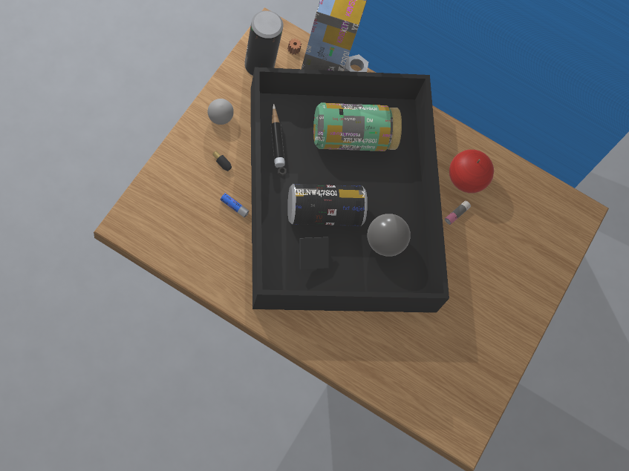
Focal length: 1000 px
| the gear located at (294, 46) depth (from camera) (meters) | 1.76 |
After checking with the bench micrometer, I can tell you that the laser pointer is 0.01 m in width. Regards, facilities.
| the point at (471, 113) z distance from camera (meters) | 2.34 |
